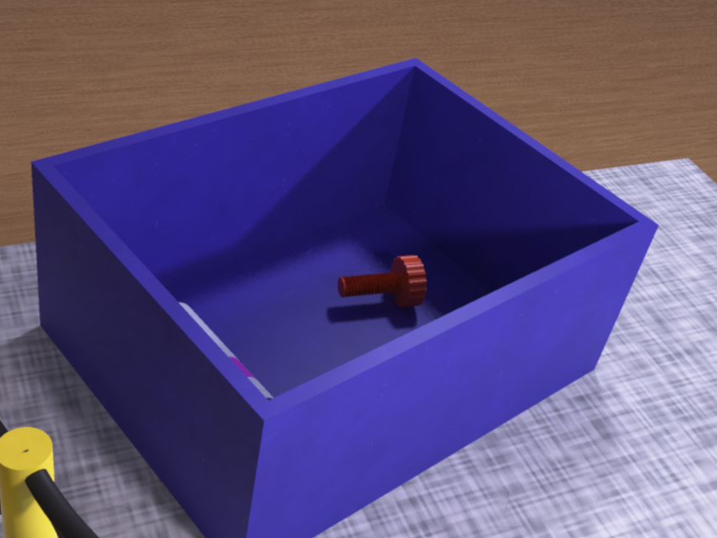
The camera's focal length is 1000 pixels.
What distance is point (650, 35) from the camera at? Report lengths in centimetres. It's roughly 320.3 cm from the lens.
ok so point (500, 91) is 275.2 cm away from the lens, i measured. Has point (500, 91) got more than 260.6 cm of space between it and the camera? yes
